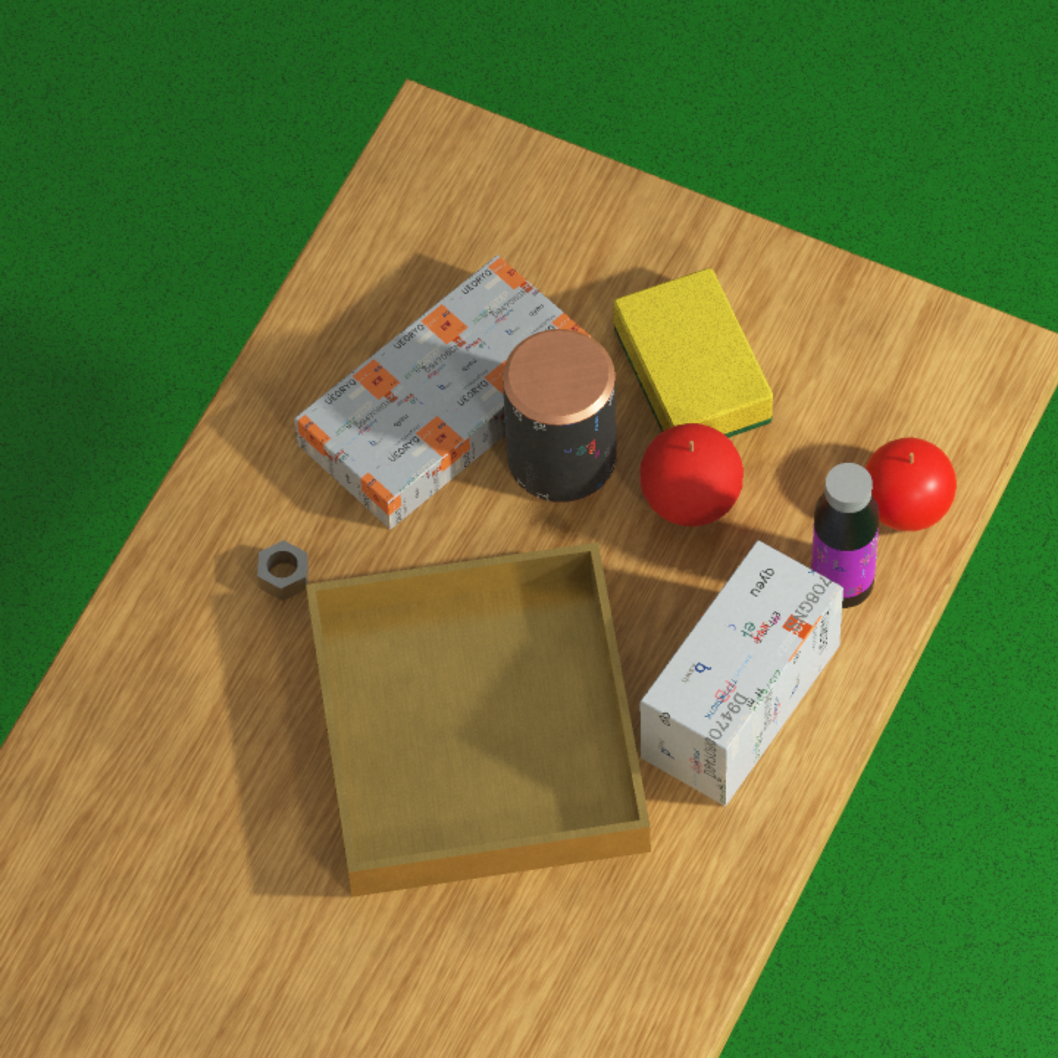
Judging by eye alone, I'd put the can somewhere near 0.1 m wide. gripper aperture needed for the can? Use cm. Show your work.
Depth ≈ 311.9 cm
Edges: (505, 417), (615, 414)
Size in pixels = √((615 − 505)² + (417 − 414)²) = 110 px
Focal length ≈ 4730 px
True size = depth × size in pixels ÷ focal length = 311.9 × 110 ÷ 4730 = 7.3 cm
